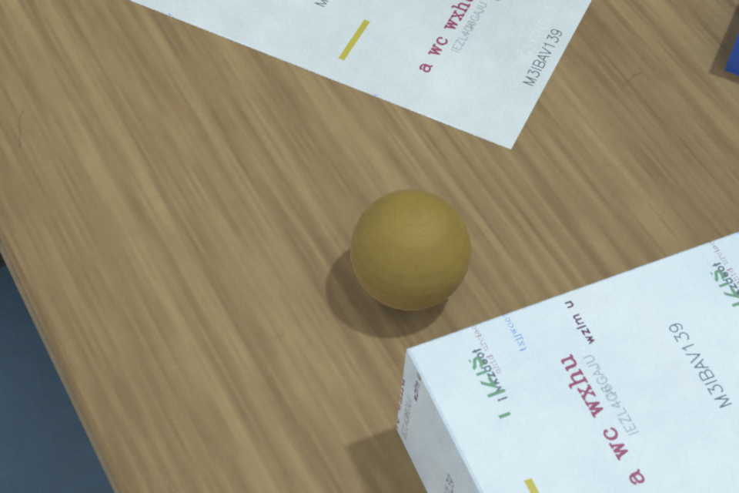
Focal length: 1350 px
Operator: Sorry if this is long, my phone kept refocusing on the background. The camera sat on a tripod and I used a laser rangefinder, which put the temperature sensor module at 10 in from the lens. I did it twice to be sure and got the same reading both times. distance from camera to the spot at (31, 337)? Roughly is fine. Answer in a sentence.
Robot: The distance between the lens and the spot at (31, 337) is 48 in.
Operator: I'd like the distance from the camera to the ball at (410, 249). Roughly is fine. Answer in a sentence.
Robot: The ball at (410, 249) is at a depth of 18 in.
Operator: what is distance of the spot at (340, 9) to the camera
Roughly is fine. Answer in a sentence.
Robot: The spot at (340, 9) sits 23 in from the camera.
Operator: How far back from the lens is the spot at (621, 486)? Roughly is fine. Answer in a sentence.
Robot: The camera is separated from the spot at (621, 486) by 16 in.
